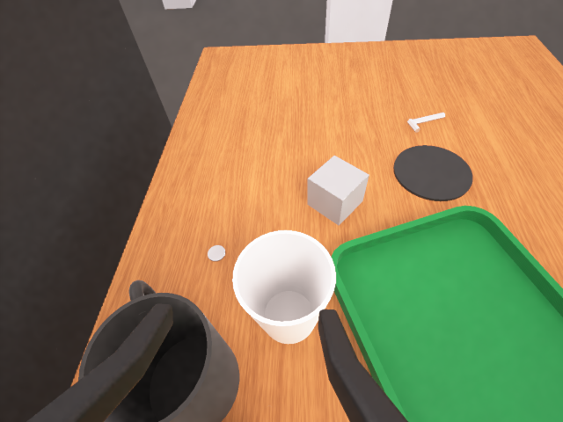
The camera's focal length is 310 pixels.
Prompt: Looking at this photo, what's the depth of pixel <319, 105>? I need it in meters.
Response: About 0.512 metres.

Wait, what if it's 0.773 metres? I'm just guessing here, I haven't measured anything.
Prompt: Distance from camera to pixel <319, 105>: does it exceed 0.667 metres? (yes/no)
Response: No.

